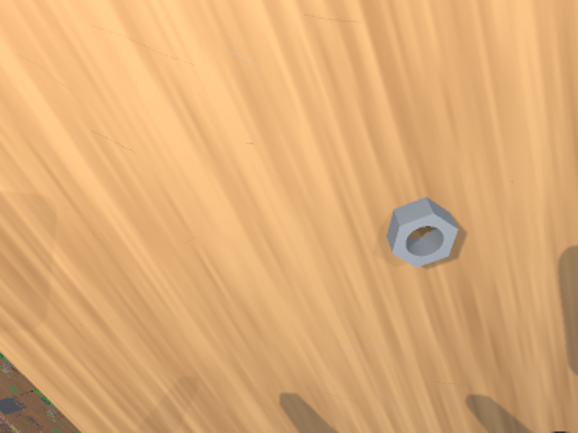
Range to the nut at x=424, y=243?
8.2 in.
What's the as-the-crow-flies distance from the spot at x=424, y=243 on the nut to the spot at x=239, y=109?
3.1 in.
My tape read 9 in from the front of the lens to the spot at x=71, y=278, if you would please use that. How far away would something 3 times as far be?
27 in.
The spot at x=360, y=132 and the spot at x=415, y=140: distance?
0.7 in.
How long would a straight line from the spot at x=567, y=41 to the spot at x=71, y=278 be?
7.5 in.
